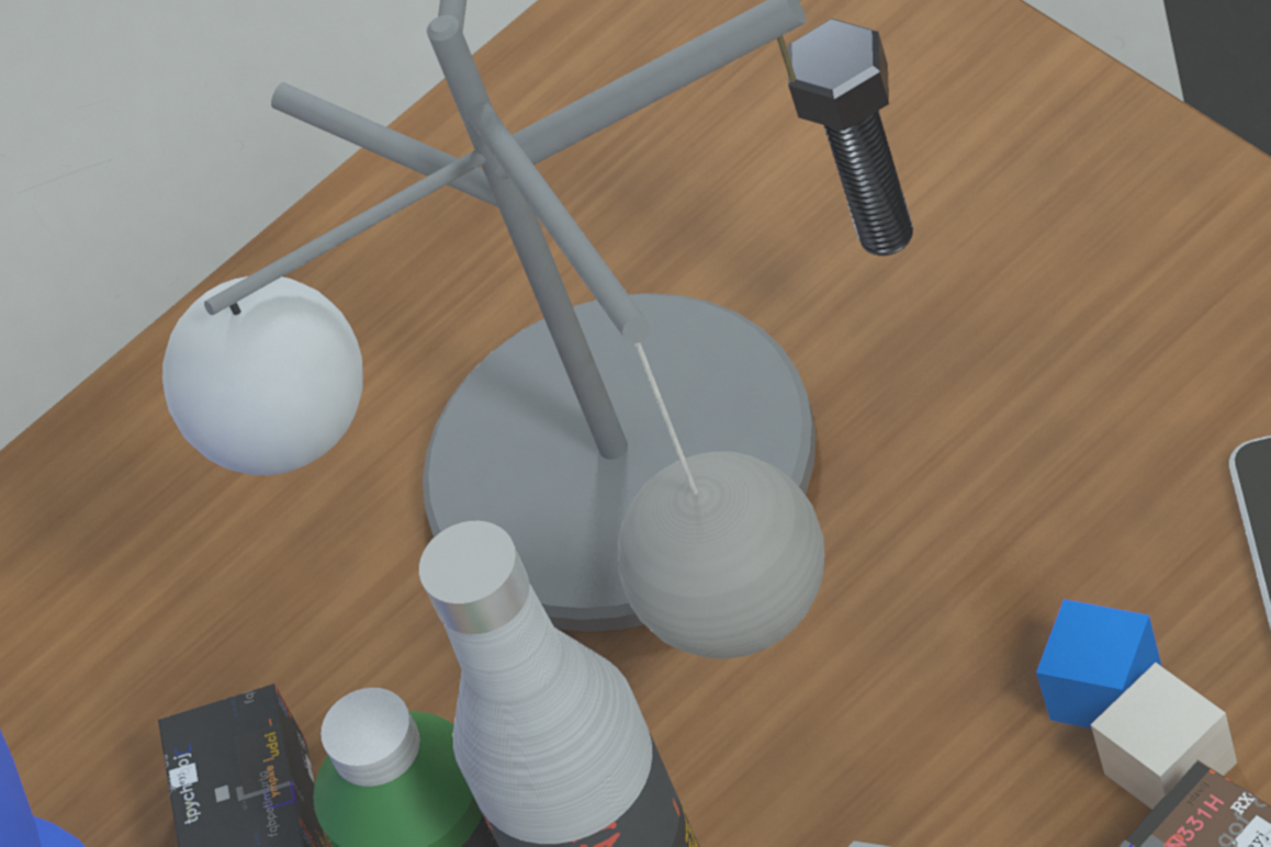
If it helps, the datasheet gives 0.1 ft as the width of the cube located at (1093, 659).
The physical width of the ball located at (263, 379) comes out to 0.2 ft.
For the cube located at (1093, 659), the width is 0.1 ft.
